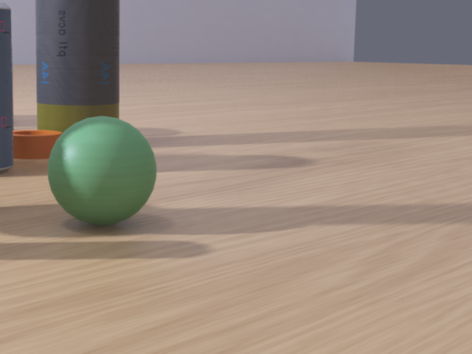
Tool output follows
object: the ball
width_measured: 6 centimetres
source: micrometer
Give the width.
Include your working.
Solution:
Real size ≈ 6.0 cm (as stated)
So the width is 6.0 cm.
